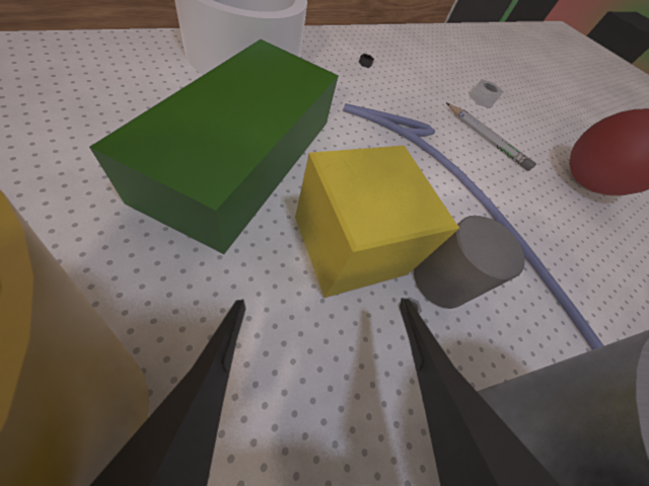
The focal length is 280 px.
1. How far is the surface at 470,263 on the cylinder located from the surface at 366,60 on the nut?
241 mm
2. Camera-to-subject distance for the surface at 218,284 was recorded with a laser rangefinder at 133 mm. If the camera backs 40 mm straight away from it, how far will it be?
173 mm
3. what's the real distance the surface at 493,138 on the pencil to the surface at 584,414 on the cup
245 mm
